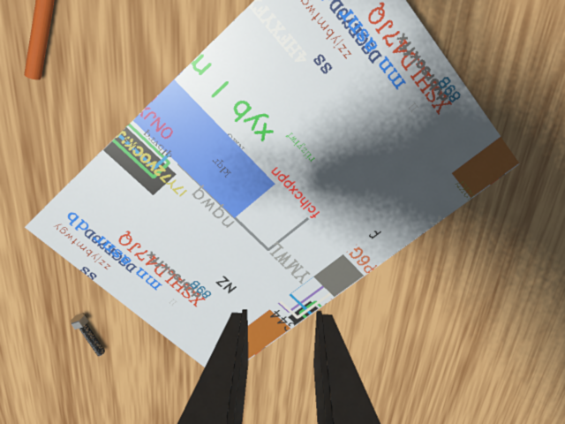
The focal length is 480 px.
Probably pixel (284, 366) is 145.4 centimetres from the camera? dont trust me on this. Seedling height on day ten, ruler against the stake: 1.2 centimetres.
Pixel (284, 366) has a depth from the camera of 28.1 centimetres.
